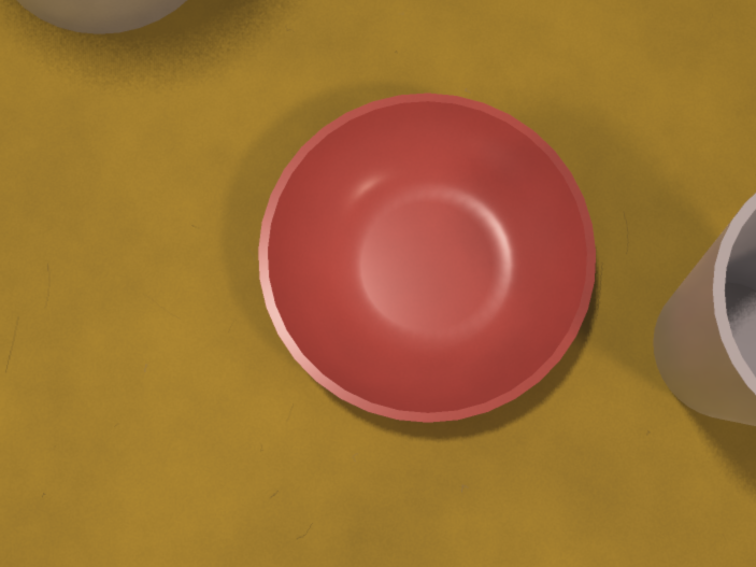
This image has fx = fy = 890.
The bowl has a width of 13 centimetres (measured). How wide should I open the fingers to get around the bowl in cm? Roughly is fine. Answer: The bowl measures 13 centimetres across.
